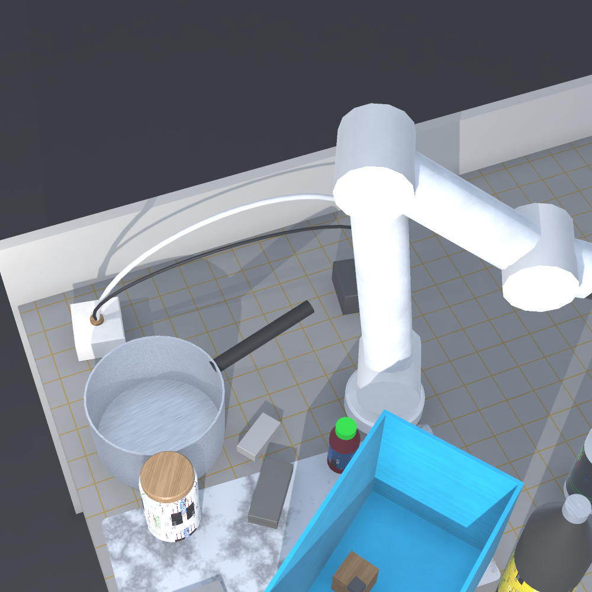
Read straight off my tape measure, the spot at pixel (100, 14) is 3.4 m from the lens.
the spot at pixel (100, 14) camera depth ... 3.4 m.
